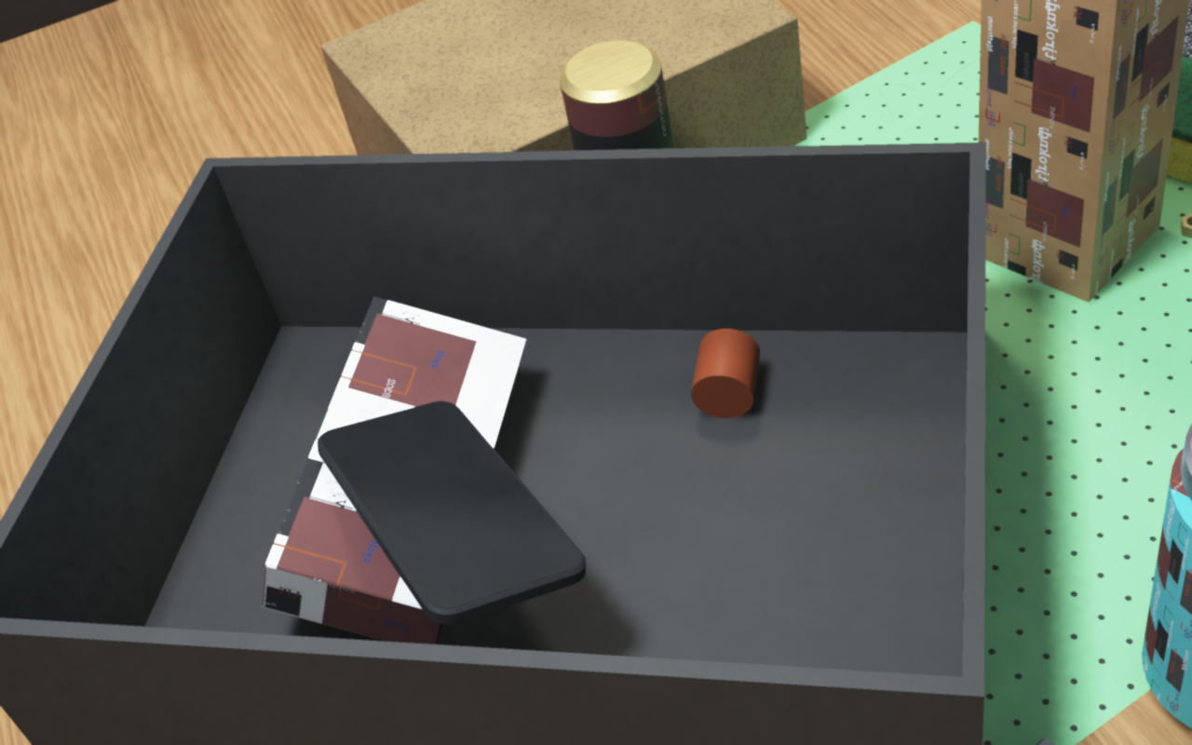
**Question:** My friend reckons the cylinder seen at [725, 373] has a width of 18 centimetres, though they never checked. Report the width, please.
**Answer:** about 3 centimetres

